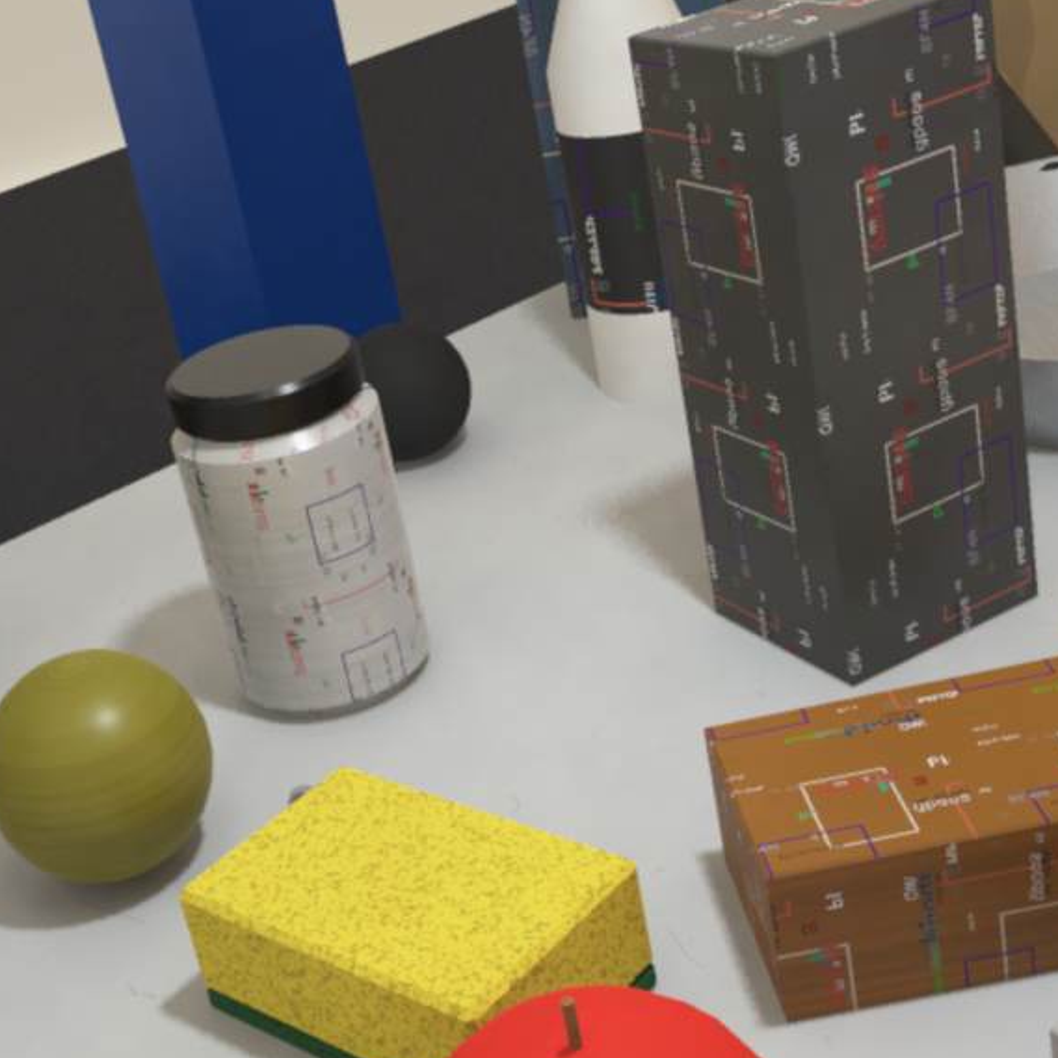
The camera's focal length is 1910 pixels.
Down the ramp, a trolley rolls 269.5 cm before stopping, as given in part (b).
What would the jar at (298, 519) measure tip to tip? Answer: Around 12.3 cm, longest side.
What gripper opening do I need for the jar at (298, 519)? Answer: Probably around 6.4 cm.
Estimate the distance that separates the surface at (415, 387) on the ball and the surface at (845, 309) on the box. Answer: Approximately 25.8 cm.
